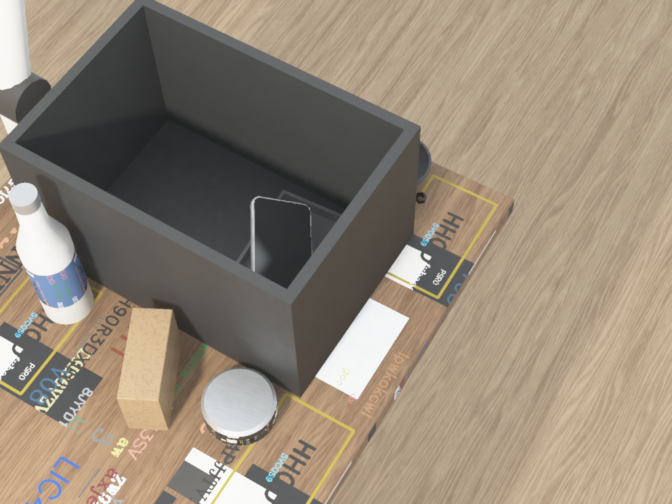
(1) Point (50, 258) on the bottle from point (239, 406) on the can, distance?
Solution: 0.26 m.
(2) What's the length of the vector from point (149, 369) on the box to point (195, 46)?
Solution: 0.38 m.
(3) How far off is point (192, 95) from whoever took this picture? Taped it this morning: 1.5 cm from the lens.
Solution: It looks closer to 1.51 m, so I'd double-check that 1.5 cm.
